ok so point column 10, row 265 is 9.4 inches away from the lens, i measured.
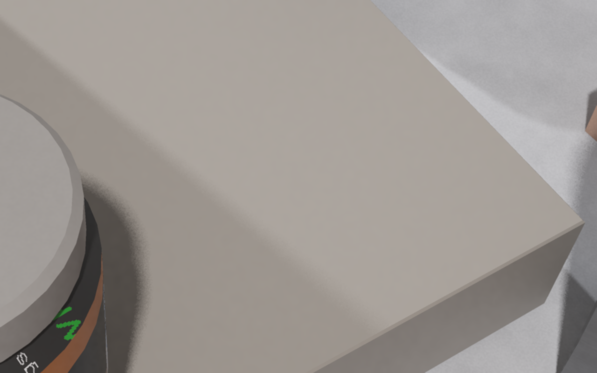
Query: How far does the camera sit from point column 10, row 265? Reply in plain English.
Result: According to the information above, 9.4 inches.
